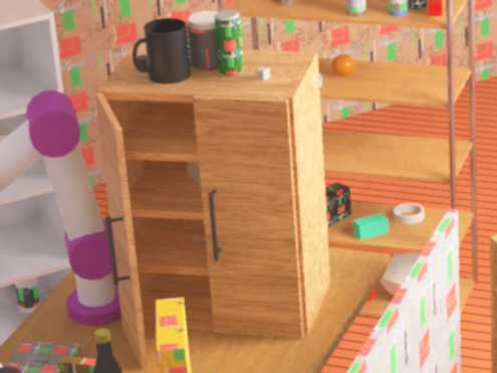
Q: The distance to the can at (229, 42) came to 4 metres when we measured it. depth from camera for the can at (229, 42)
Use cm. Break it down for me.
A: Depth = 400.0 cm (as stated)
Answer: 400.0 cm
